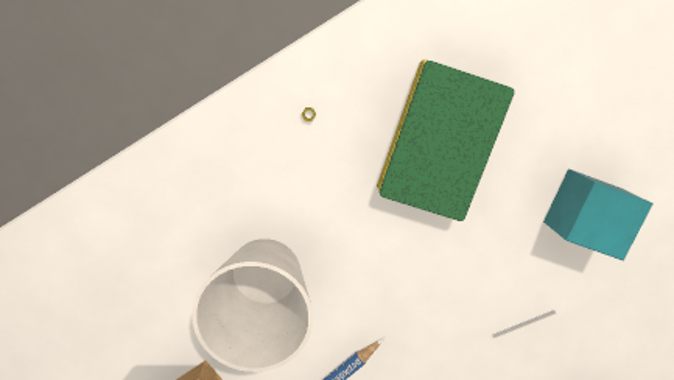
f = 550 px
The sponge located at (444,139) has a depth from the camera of 39.6 cm.
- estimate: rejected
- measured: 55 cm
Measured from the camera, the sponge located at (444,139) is 55 cm away.
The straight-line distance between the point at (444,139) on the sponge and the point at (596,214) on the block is 16.6 cm.
